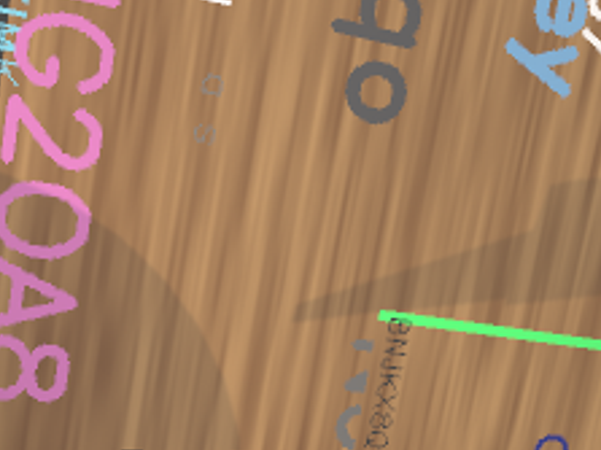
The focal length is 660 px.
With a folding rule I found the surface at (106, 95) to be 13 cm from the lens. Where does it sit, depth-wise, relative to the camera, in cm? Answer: 13 cm
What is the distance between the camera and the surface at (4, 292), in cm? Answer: 12.4 cm
